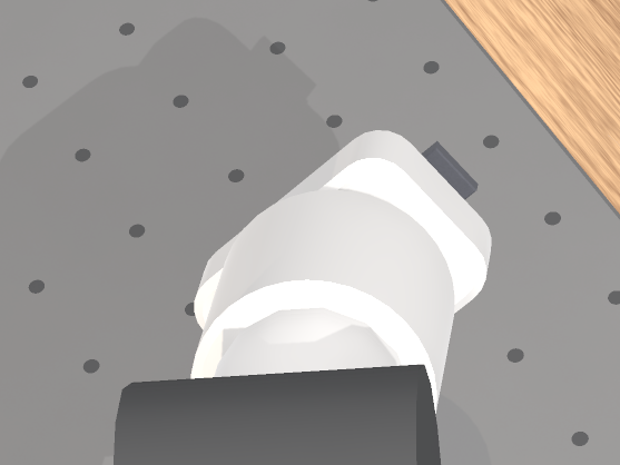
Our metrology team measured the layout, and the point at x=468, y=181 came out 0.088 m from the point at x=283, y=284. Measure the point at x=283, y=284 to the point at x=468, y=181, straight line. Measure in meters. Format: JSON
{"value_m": 0.088}
